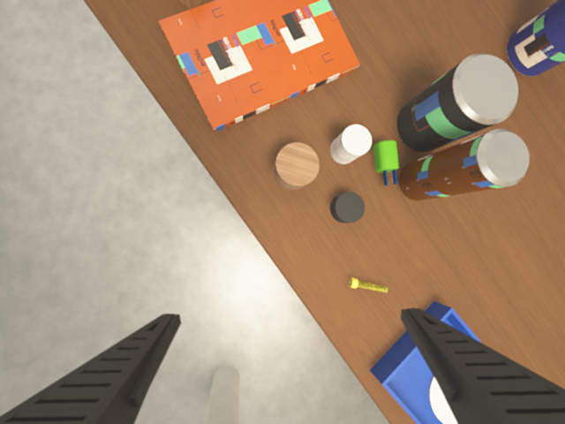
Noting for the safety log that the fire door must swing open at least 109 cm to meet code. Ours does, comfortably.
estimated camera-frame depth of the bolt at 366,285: 35 cm.
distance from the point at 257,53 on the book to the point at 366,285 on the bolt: 32 cm.
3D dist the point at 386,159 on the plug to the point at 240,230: 70 cm.
